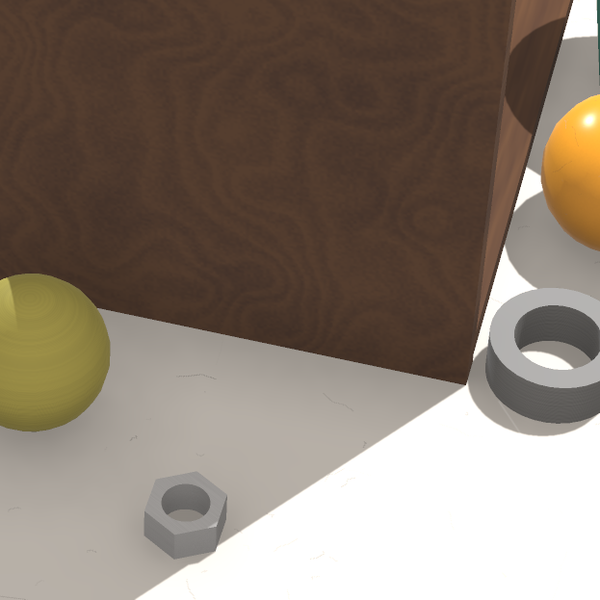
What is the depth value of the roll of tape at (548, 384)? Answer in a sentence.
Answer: The distance between the lens and the roll of tape at (548, 384) is 109.9 cm.
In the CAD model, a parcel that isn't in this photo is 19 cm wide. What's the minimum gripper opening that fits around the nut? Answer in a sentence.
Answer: In reality, the nut is 2.8 cm wide.
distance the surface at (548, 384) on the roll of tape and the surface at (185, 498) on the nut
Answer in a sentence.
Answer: The 3D distance between the surface at (548, 384) on the roll of tape and the surface at (185, 498) on the nut comes to 13.7 cm.
